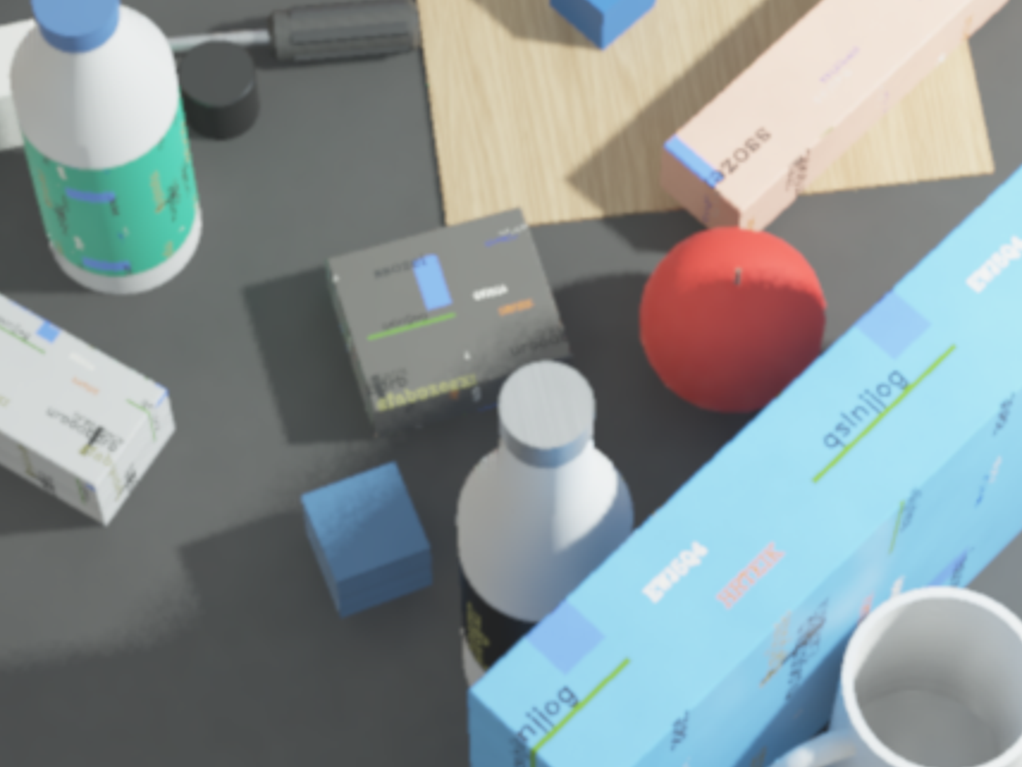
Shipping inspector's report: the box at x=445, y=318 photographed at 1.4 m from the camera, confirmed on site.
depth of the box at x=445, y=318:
1.4 m.
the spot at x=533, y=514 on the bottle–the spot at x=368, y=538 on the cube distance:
0.16 m.
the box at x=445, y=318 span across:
0.08 m.
